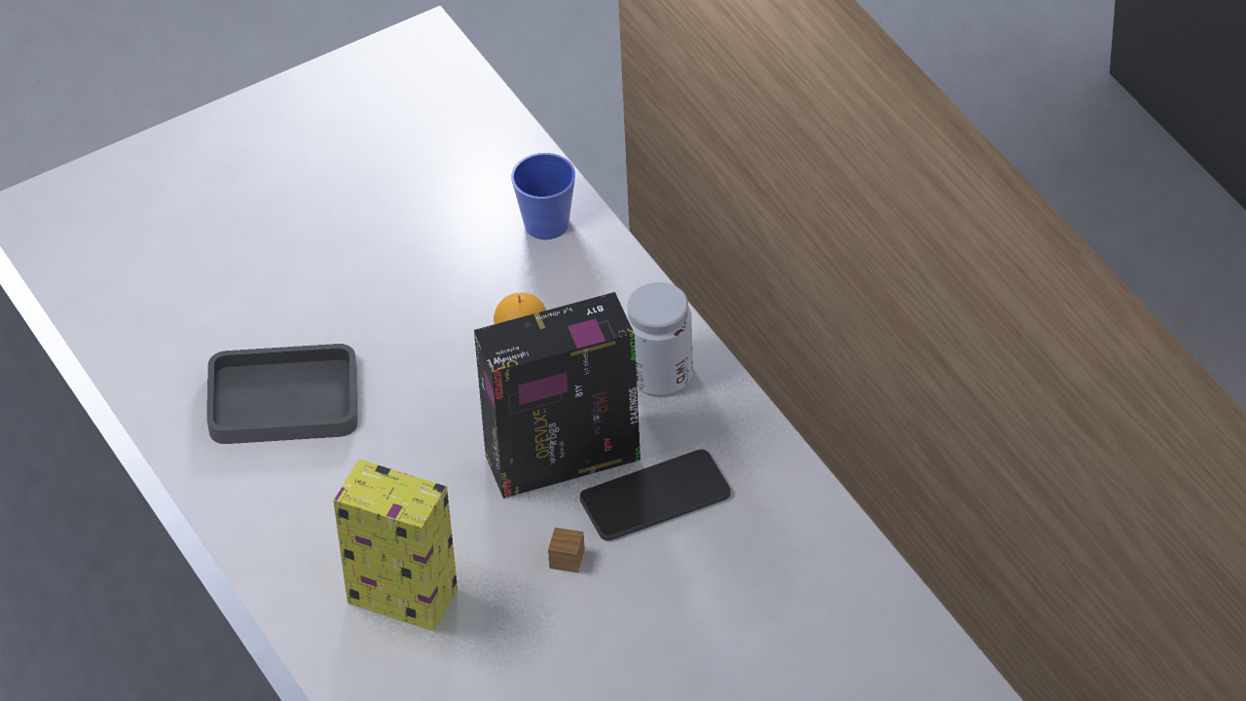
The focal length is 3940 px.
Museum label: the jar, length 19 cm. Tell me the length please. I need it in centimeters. 19 cm
